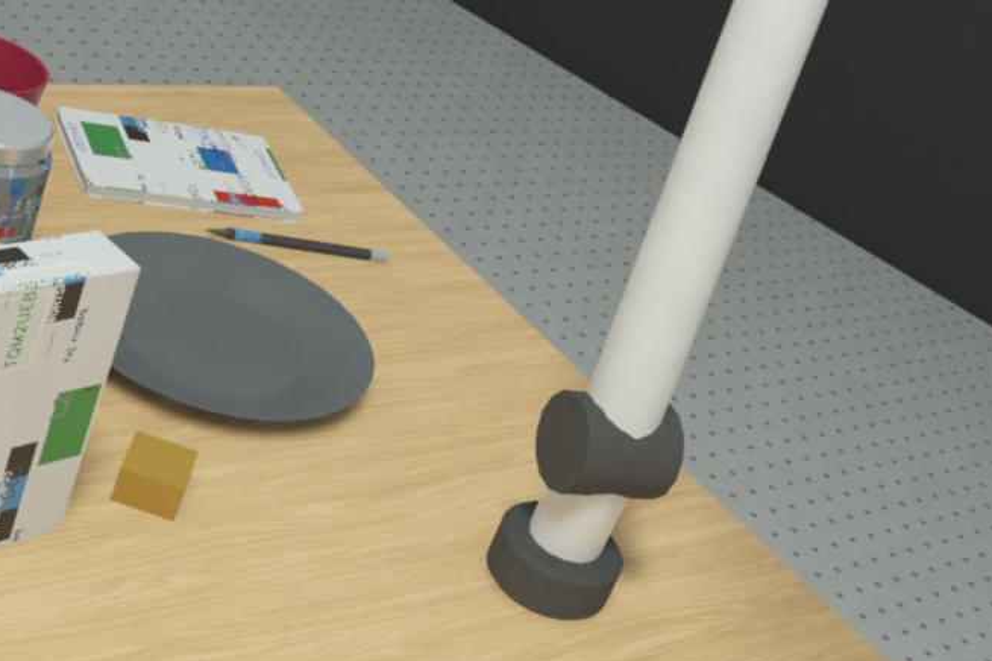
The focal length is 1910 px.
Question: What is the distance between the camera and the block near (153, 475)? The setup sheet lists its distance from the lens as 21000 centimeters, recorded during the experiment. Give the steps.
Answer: 21000 centimeters can't be right, so I'll go by the picture.
Physical size ≈ 3.9 cm
Edges: (121, 464), (186, 486)
Size in pixels = √((186 - 121)² + (486 - 464)²) = 69 px
Depth = focal length · physical size / size in pixels = 1910 · 3.9 / 69 = 108.0 cm
